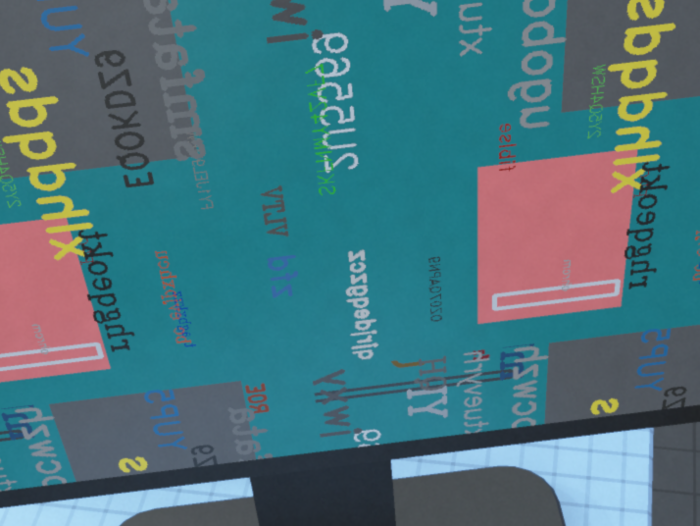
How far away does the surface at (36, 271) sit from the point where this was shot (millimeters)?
415
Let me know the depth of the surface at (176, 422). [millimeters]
473
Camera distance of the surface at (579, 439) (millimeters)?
678
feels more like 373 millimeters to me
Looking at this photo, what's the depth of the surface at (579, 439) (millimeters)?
678
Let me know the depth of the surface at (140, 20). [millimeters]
356
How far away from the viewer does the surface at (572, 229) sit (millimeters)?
426
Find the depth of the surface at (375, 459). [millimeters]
500
